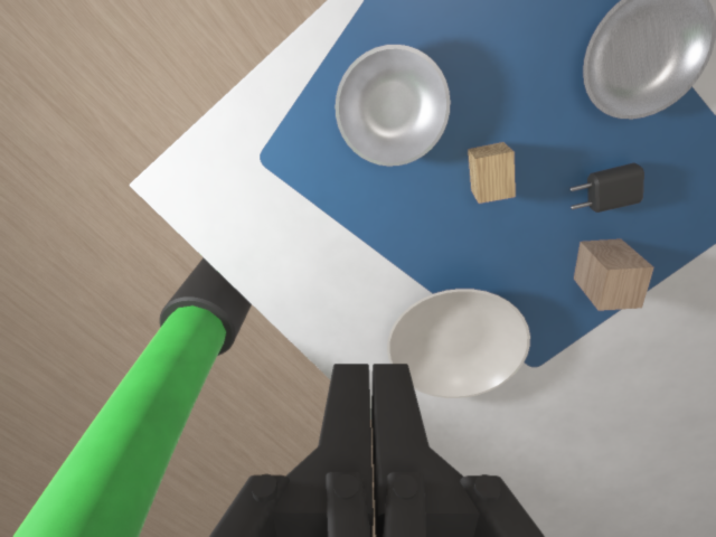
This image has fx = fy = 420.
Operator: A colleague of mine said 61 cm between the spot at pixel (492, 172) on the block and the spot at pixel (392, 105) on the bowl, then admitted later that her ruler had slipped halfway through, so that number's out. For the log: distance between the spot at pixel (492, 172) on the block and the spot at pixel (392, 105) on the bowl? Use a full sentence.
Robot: The distance from the spot at pixel (492, 172) on the block to the spot at pixel (392, 105) on the bowl is 10.7 cm.
